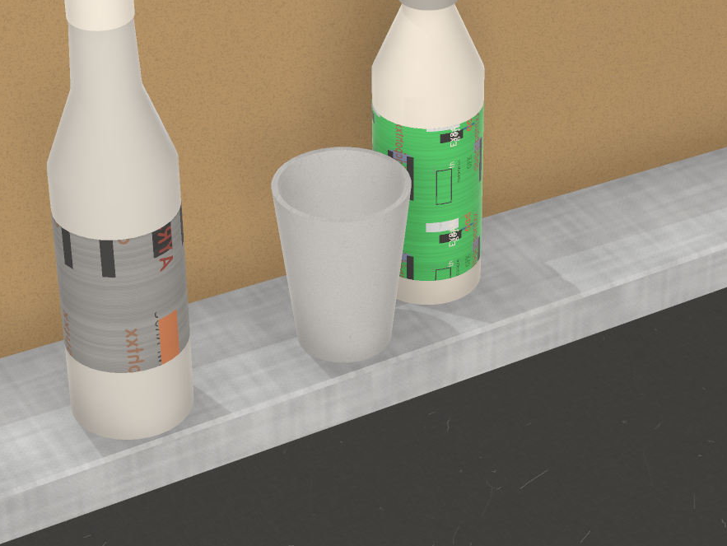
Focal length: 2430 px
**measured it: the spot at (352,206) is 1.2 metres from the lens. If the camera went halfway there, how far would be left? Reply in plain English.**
Going by the figure you gave, it's 0.6 metres.

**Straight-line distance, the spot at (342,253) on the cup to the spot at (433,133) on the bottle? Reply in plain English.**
It comes to 0.078 metres.

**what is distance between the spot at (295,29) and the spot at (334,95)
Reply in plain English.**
0.047 metres

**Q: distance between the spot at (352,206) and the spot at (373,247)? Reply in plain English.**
Straight line: 0.056 metres.

